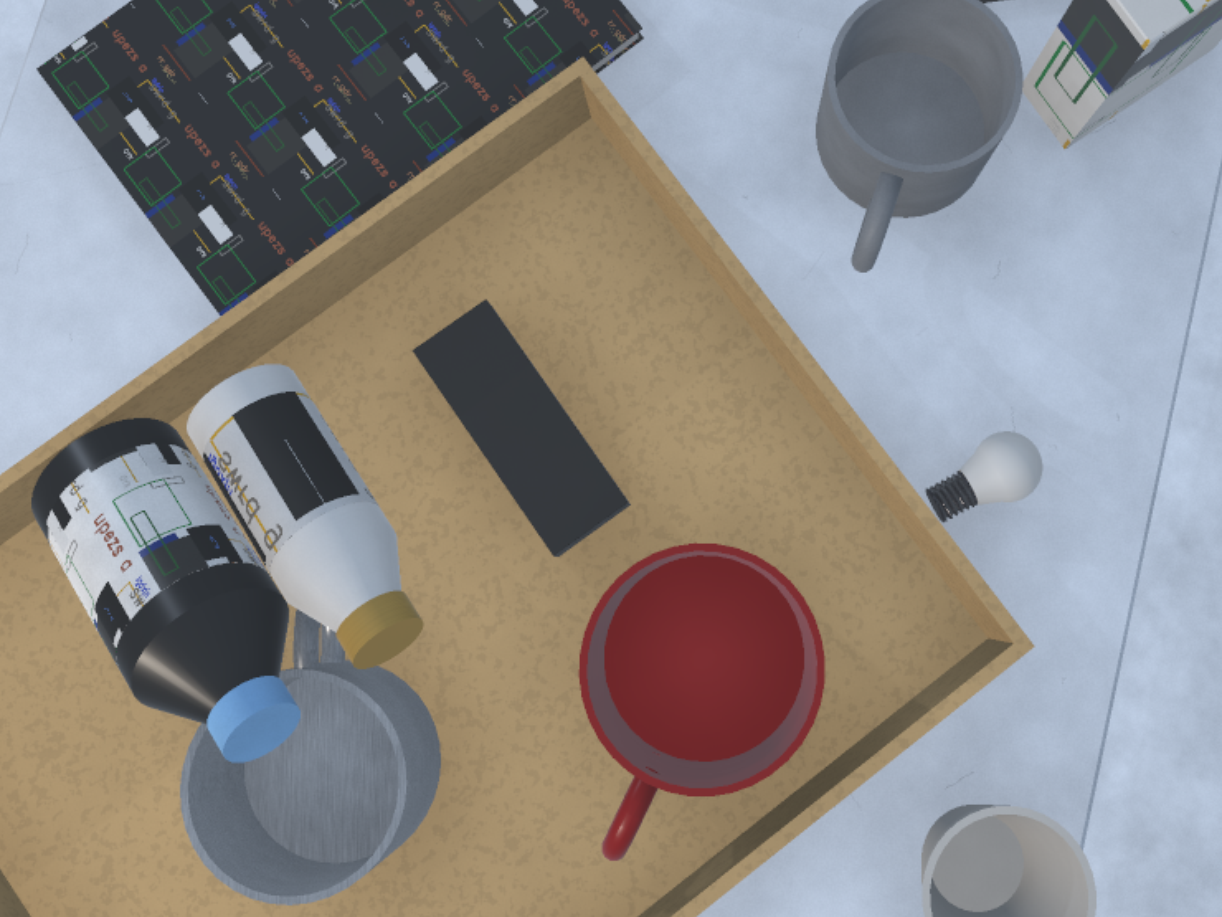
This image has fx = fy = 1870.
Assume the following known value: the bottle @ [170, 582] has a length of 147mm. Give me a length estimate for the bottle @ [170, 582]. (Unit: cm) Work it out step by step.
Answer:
Actual size: about 14.7 cm (your figure)
Answer: 14.7 cm
